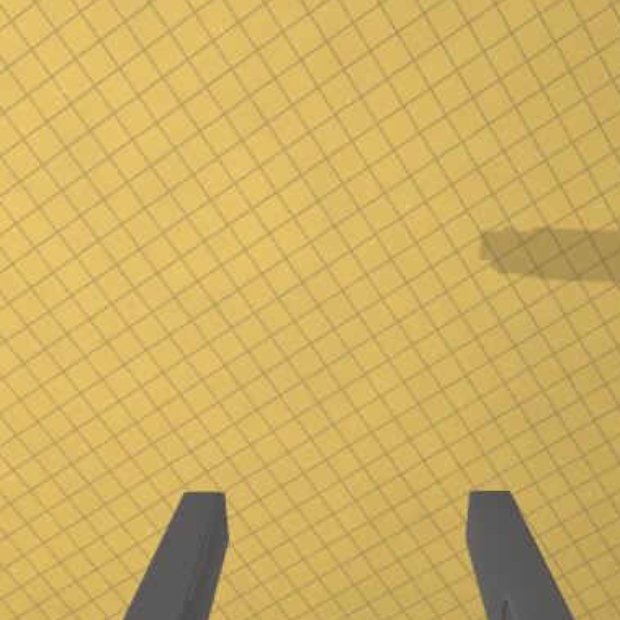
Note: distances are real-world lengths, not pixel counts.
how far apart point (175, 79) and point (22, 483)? 33.6 cm
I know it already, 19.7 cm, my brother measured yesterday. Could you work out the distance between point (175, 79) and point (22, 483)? That's given as 19.7 cm.
